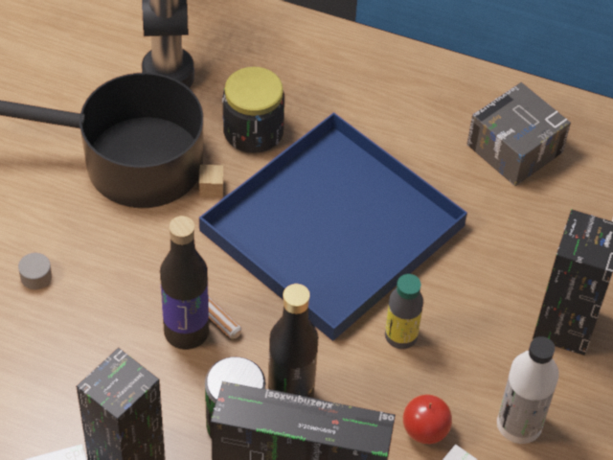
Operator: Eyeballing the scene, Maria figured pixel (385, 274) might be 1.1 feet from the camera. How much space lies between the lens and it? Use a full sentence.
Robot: Relative to the camera, pixel (385, 274) sits at a depth of 7 feet.
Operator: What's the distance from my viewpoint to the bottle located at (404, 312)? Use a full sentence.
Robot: Measured from the camera, the bottle located at (404, 312) is 6.6 feet away.
